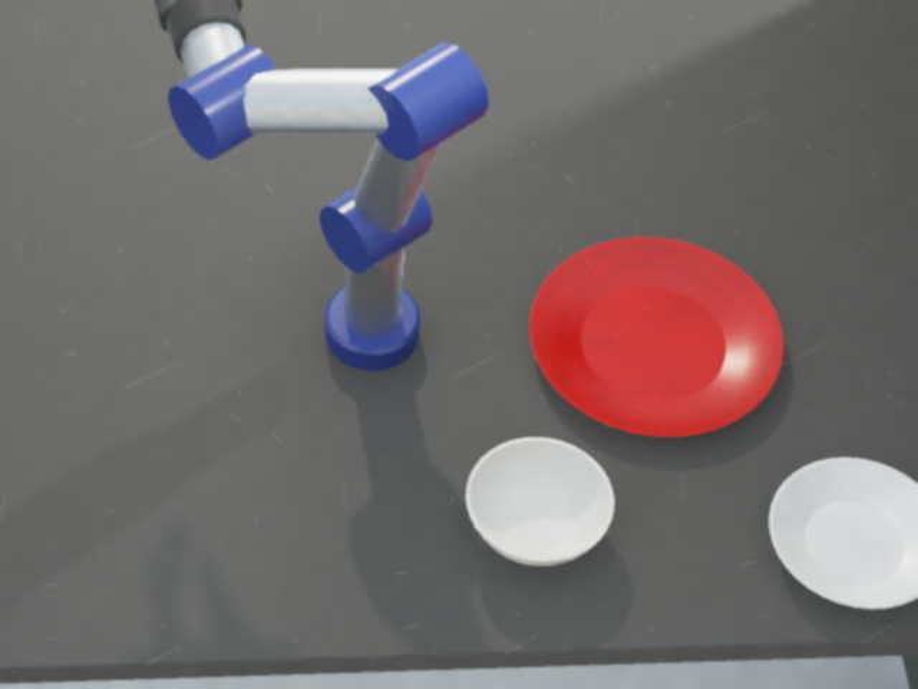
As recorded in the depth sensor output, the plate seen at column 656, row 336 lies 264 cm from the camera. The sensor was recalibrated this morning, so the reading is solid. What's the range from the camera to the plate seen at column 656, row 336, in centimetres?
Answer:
264 cm
